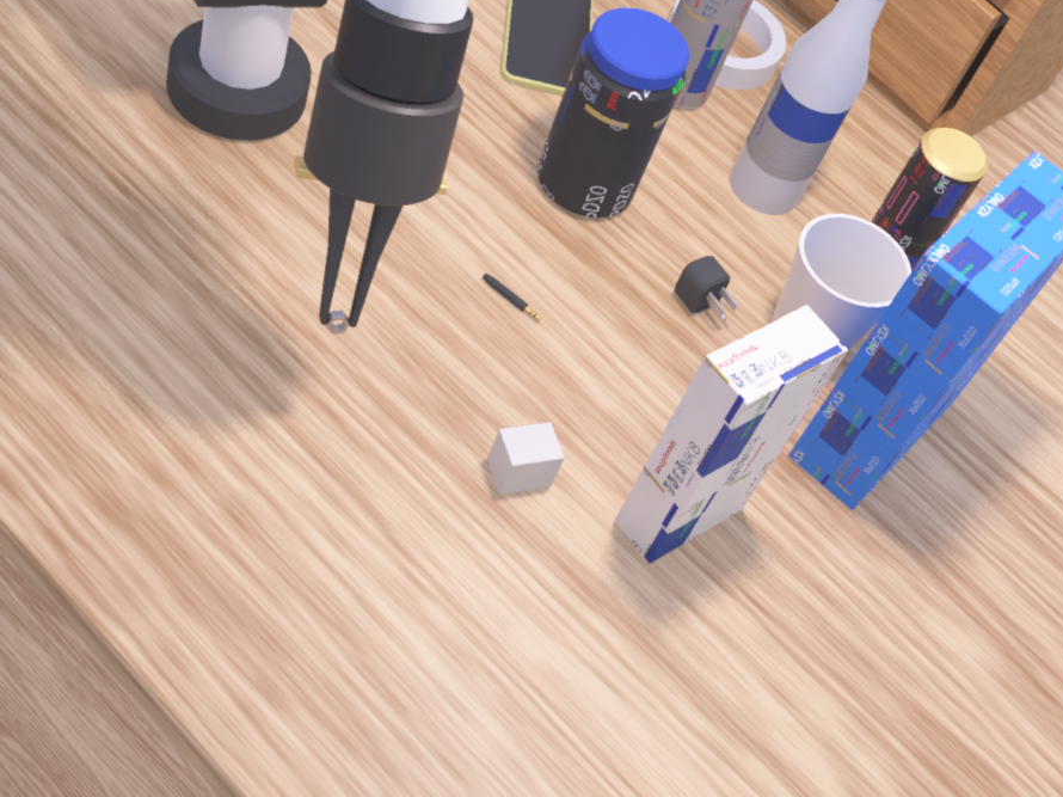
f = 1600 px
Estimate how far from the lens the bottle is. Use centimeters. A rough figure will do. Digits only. 118
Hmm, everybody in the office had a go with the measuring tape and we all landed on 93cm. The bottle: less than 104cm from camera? yes
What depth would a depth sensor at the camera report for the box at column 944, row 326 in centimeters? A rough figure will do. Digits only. 77
